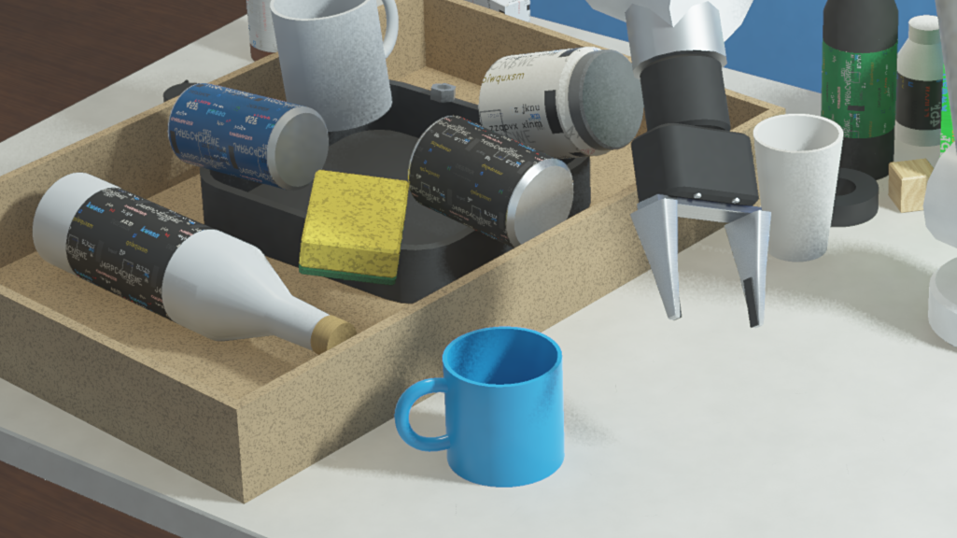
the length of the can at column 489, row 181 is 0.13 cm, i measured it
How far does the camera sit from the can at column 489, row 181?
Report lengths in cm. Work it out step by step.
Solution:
0.13 cm can't be right, so I'll go by the picture.
Actual span ≈ 12.6 cm
Endpoints: (414, 149), (566, 217)
Span in the image = √((566 − 414)² + (217 − 149)²) = 167 px
Focal length ≈ 2960 px
Depth = focal length × actual span ÷ span in the image = 2960 × 12.6 ÷ 167 = 223.3 cm
